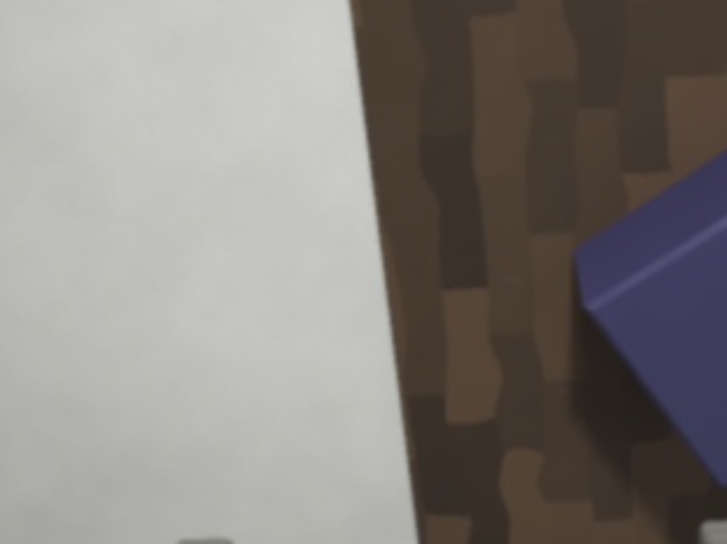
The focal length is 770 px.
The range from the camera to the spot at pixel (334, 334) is 19 centimetres.
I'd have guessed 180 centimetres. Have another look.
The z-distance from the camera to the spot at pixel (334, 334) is 19 centimetres.
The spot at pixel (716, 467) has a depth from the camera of 15 centimetres.
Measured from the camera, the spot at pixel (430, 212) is 17 centimetres away.
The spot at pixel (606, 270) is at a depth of 15 centimetres.
